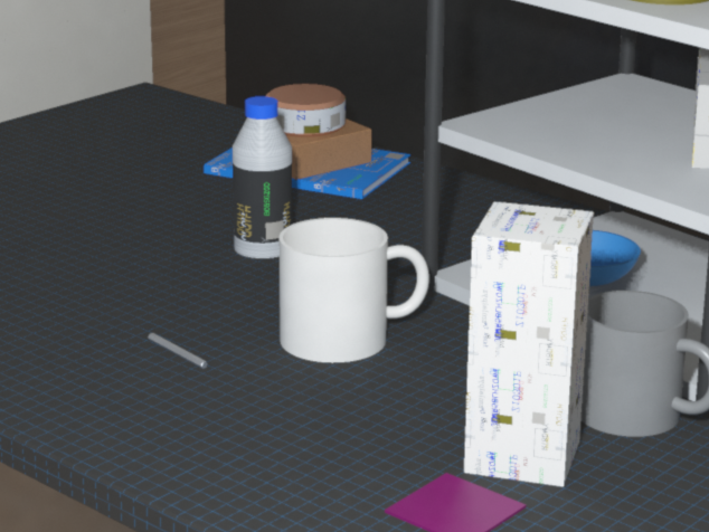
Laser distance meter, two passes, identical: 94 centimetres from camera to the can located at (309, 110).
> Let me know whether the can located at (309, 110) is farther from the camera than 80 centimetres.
Yes
